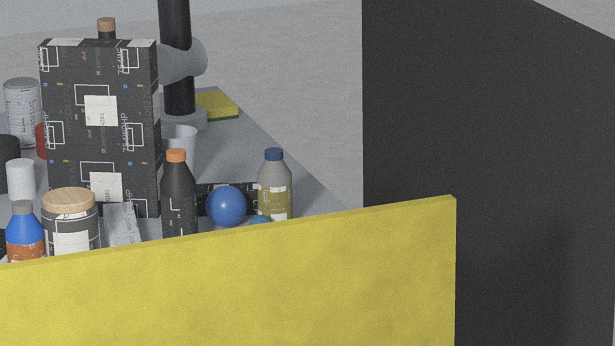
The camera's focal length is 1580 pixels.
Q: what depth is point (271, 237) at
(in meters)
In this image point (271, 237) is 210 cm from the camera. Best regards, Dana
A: 2.1 metres
